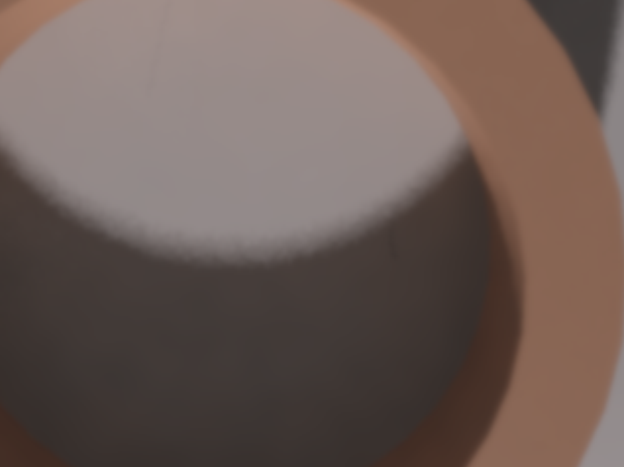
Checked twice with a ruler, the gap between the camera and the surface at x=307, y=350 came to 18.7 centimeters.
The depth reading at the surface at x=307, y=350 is 18.7 centimeters.
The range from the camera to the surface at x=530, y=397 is 15.5 centimeters.
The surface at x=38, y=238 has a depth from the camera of 18.3 centimeters.
